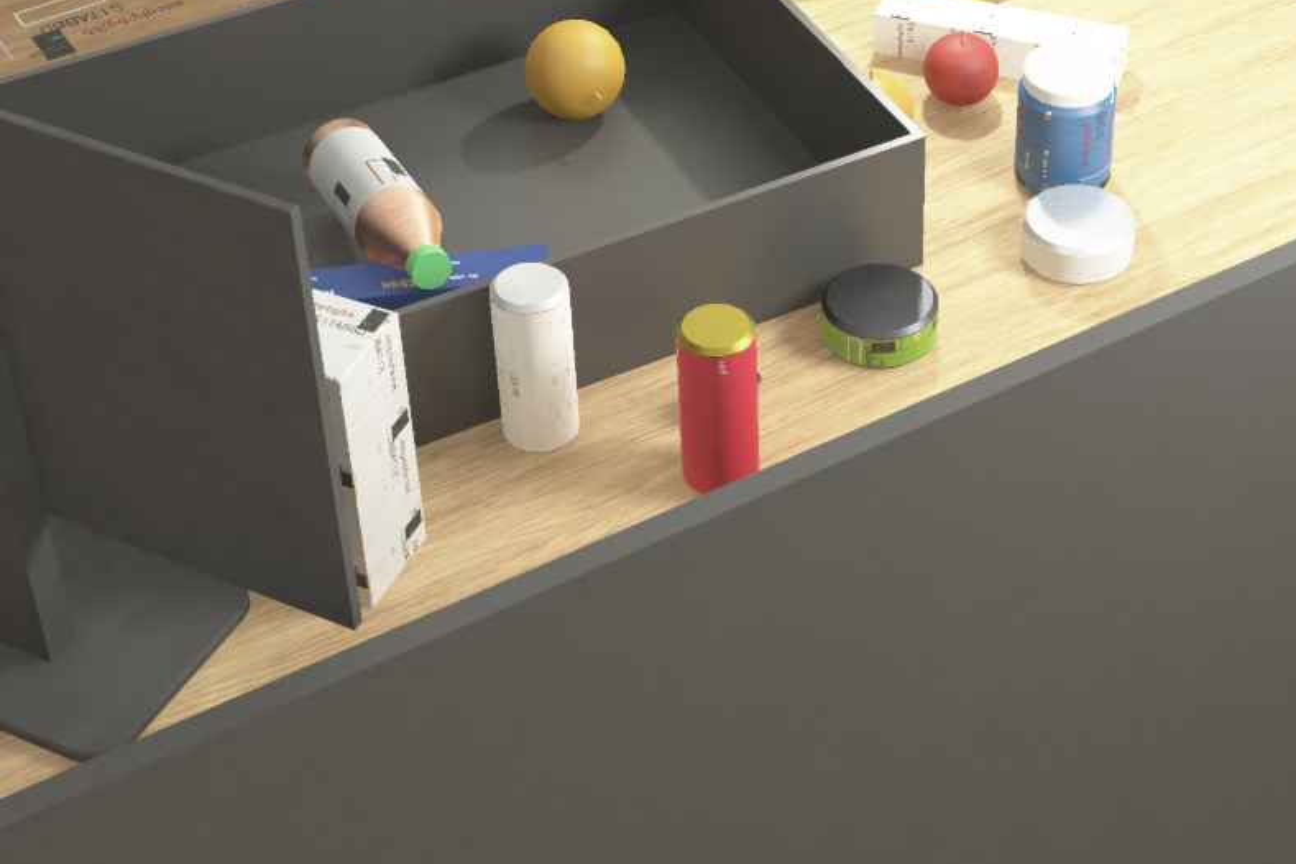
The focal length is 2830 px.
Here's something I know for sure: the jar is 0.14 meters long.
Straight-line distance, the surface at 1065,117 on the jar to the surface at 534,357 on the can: 0.61 meters.
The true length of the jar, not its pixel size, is 0.14 meters.
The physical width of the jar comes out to 0.1 meters.
